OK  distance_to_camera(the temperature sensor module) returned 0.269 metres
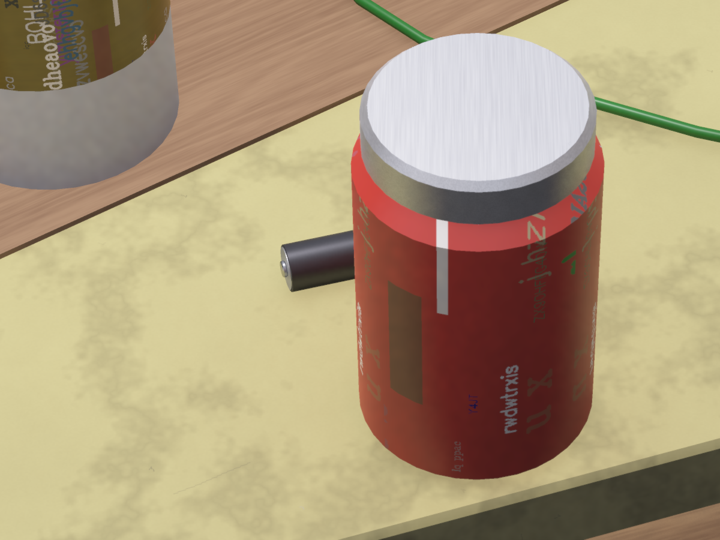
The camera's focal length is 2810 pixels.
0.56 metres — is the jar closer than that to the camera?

no

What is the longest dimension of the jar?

approximately 0.123 metres

